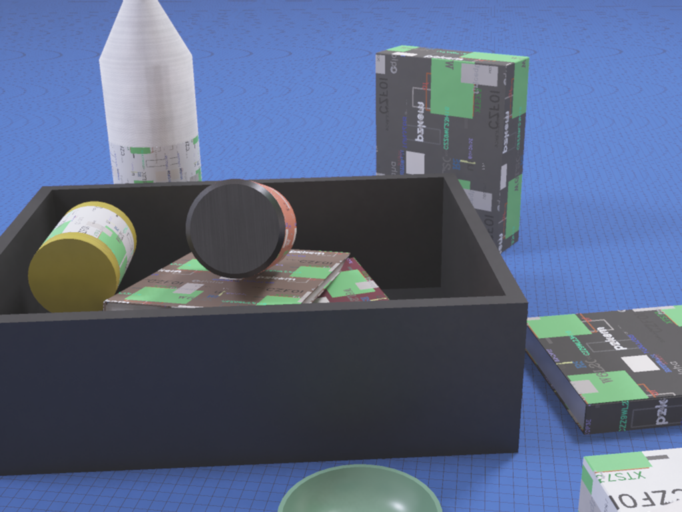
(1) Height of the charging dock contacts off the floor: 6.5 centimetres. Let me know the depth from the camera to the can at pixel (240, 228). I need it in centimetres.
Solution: 66.1 centimetres
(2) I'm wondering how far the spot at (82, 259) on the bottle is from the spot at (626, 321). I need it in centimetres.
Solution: 46 centimetres
